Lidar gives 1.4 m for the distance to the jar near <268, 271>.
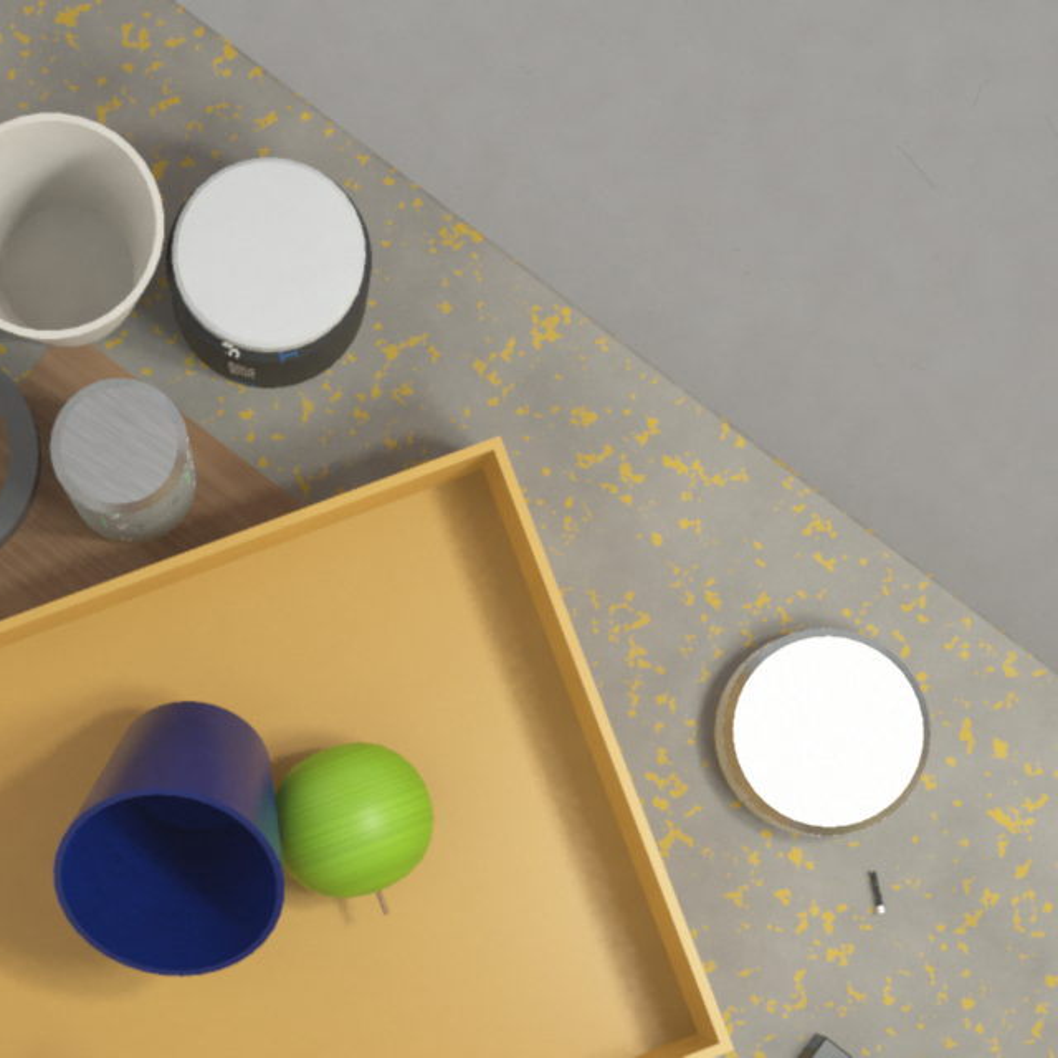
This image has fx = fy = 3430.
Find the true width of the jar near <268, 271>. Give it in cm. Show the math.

Distance ~ 140.0 cm, as given
Endpoints: (167, 272), (371, 272)
Span in the image = 371 - 167 = 204 px
Physical span = distance * span in the image / focal length = 140.0 * 204 / 3430 = 8.3 cm
